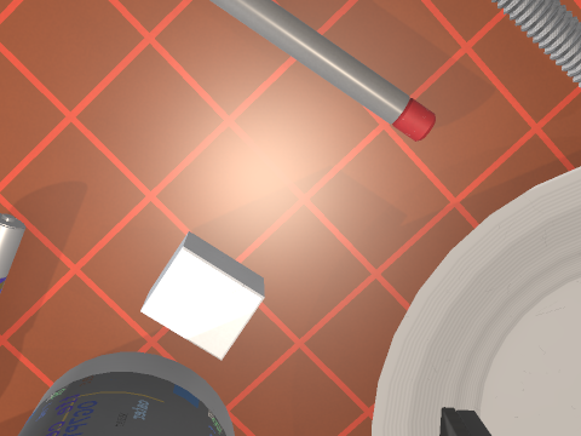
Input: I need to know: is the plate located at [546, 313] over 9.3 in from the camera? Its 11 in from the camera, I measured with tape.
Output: yes
